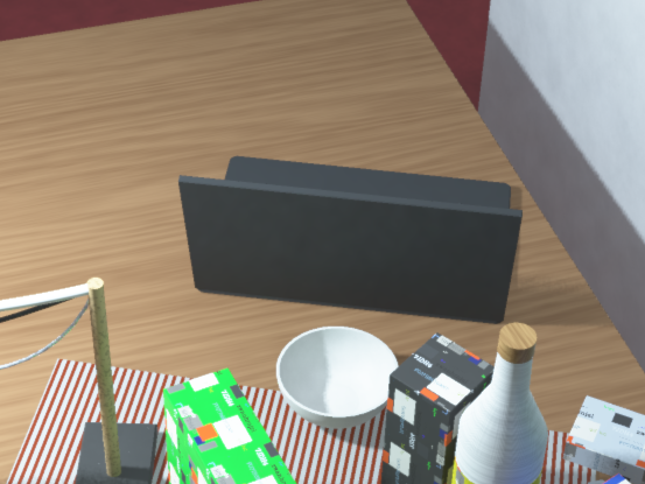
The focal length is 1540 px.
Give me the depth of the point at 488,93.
Close to 2.36 m.
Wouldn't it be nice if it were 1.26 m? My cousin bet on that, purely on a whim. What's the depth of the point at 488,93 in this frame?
The camera is 2.36 m from the point at 488,93.
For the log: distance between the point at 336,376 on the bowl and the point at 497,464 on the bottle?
Approximately 0.34 m.
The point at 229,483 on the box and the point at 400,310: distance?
Somewhere around 0.5 m.
